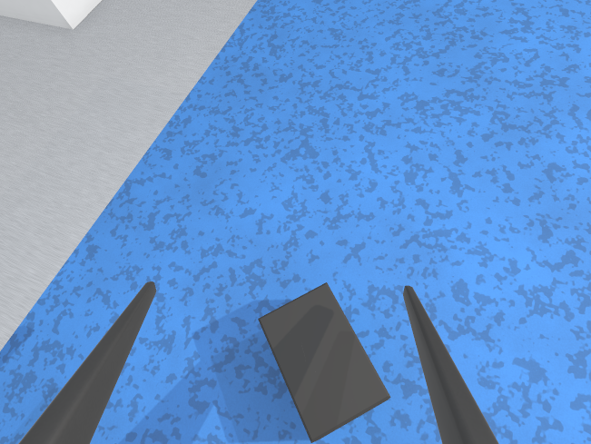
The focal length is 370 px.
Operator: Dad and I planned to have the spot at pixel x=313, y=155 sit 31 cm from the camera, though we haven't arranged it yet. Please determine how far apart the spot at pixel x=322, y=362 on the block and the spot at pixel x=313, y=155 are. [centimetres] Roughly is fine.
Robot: roughly 14 cm
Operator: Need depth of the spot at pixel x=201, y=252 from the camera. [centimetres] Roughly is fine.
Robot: roughly 24 cm
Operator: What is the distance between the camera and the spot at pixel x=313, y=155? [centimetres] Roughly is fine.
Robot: roughly 26 cm
